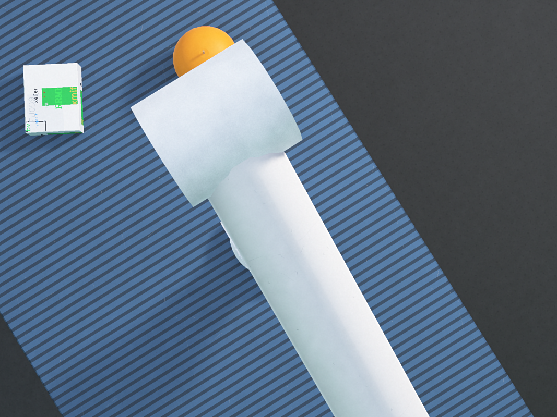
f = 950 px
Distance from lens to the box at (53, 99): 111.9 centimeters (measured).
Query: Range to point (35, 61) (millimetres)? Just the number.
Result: 1148
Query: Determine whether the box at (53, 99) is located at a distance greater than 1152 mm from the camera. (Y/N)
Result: N
